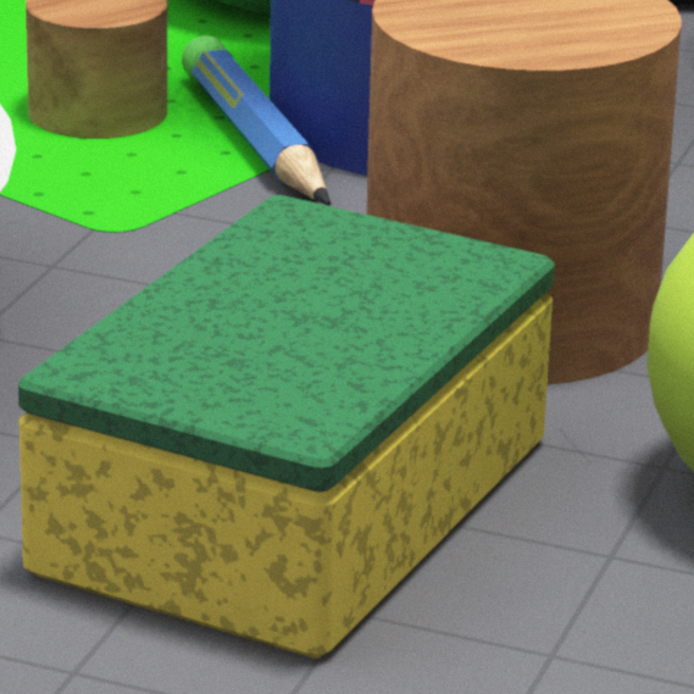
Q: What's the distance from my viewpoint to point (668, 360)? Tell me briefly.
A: The distance from the camera to point (668, 360) is 53.3 centimeters.
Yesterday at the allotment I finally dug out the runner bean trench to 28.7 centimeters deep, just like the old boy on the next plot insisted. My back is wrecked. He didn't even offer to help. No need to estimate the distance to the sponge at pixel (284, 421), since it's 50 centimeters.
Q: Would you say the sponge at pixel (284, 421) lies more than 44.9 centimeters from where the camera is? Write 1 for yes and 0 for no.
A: 1
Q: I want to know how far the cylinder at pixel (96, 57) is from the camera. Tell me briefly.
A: The cylinder at pixel (96, 57) has a depth from the camera of 69.2 centimeters.
